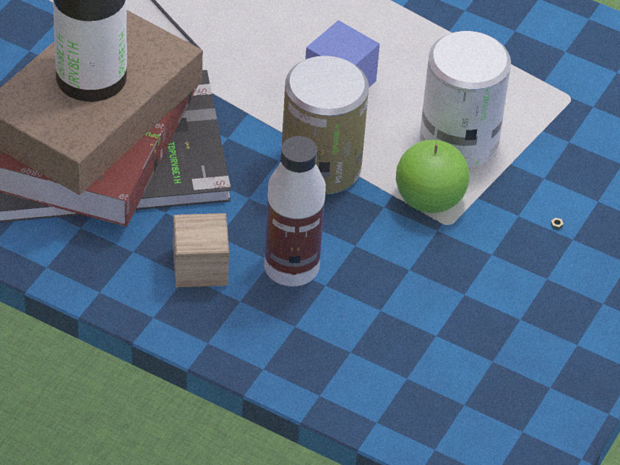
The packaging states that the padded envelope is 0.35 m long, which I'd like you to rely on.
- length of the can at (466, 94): 0.11 m.
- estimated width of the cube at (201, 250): 0.05 m.
